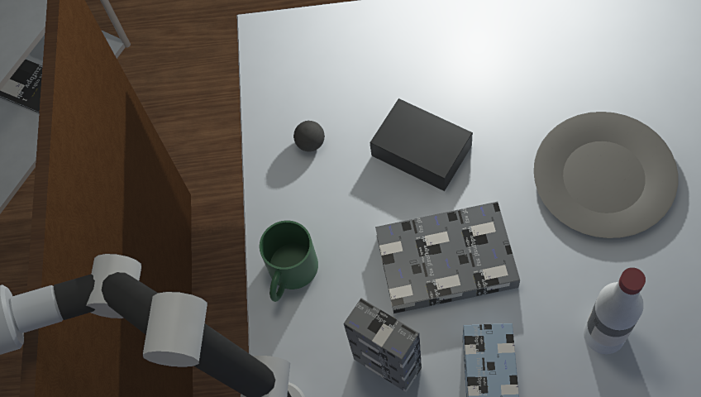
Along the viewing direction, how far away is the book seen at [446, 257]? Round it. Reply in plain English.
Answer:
1.4 metres from the camera.
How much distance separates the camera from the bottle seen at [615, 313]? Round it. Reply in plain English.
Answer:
1.2 metres or so.
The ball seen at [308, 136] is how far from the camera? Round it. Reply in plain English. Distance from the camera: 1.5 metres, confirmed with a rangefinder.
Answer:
It's 1.5 metres.
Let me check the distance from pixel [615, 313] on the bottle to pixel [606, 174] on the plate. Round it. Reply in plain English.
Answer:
I get 0.3 metres.
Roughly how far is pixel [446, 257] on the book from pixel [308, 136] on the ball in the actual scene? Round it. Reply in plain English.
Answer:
Straight line: 0.3 metres.
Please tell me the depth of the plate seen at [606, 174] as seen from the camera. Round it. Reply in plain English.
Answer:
1.5 metres from the camera.
